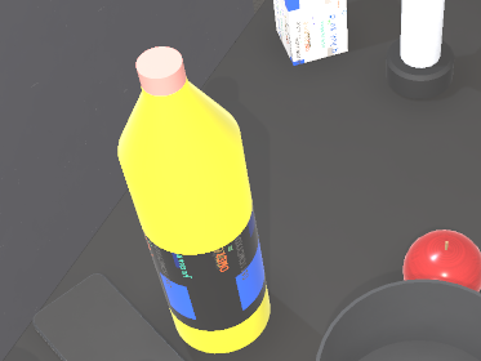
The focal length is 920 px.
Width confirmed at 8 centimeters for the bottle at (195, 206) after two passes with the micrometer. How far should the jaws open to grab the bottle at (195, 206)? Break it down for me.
Real size = 8.0 cm (as stated)
No estimate is needed, so the answer is 8.0 cm.
